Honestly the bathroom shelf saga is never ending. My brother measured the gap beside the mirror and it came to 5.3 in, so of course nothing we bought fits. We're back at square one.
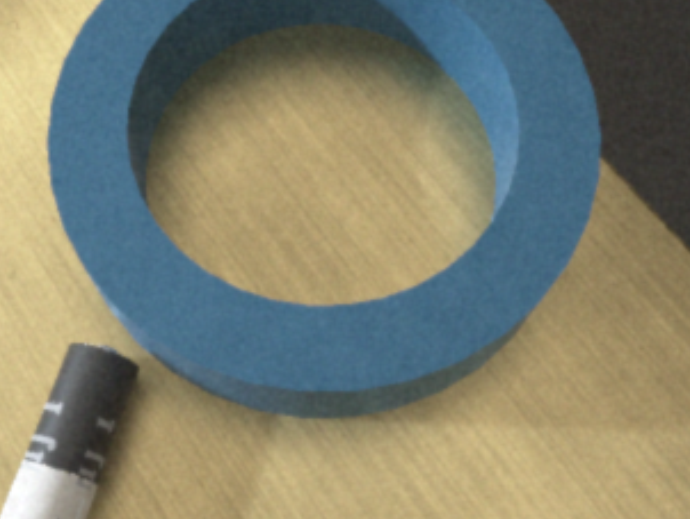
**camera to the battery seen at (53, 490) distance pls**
6.5 in

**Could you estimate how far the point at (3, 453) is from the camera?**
7.1 in

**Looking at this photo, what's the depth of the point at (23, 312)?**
7.5 in

